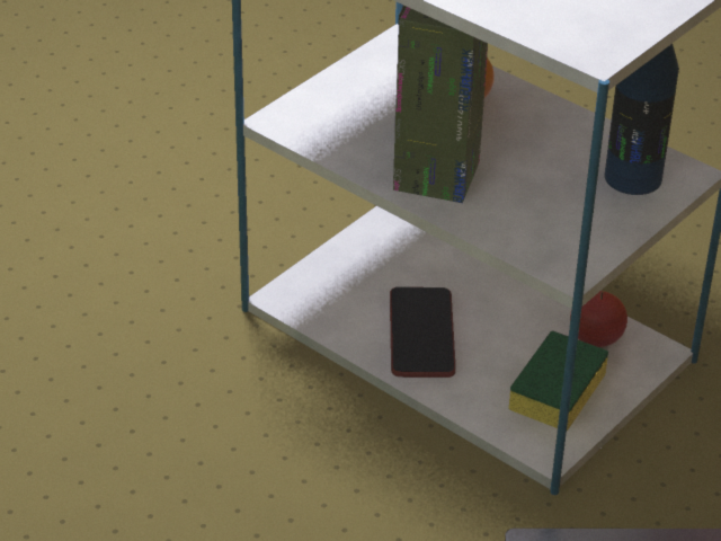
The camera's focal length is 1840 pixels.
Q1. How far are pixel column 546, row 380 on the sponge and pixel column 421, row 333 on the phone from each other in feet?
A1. approx 0.6 feet

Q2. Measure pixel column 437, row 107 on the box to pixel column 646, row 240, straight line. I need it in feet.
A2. Estimated: 0.8 feet.

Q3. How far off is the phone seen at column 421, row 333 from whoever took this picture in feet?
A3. 6.9 feet, roughly.

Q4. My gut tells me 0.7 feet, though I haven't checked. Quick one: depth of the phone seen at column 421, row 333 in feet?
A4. The camera is 6.9 feet from the phone seen at column 421, row 333.

